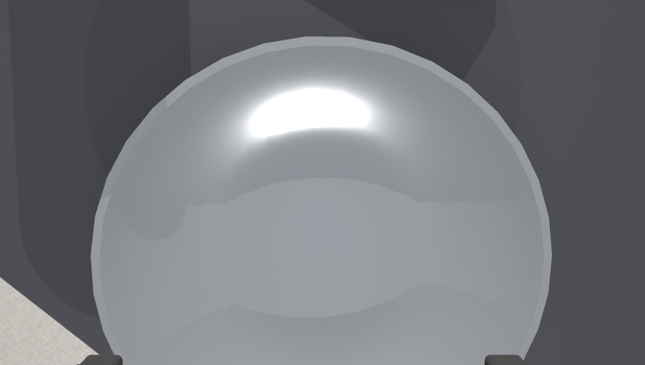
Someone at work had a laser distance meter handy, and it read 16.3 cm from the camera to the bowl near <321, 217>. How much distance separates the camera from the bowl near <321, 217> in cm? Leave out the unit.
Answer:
16.3
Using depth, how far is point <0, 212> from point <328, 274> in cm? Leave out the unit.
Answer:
12
